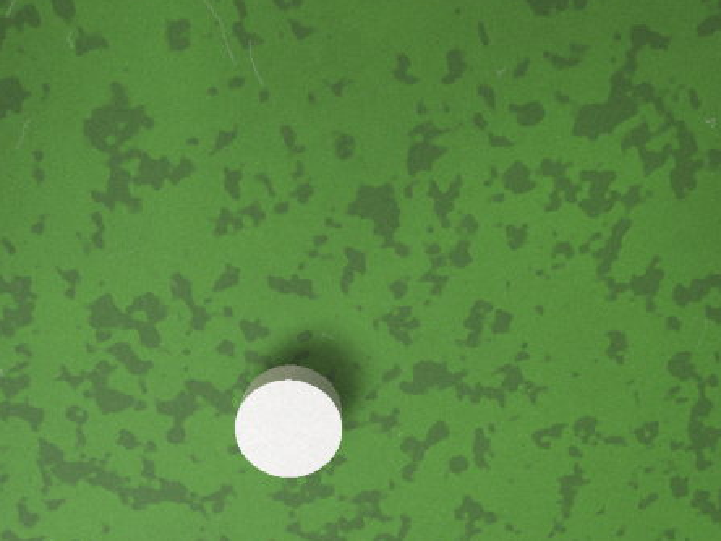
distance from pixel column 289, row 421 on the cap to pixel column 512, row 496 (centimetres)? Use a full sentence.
The segment joining pixel column 289, row 421 on the cap and pixel column 512, row 496 has a length of 7.3 cm.
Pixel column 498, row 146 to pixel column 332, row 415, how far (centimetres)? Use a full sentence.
Measured point to point, pixel column 498, row 146 and pixel column 332, row 415 are 8.2 cm apart.
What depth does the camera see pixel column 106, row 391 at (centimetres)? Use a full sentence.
Pixel column 106, row 391 has a depth from the camera of 18 cm.
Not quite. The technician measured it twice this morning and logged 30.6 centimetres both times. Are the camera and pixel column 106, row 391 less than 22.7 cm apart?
no
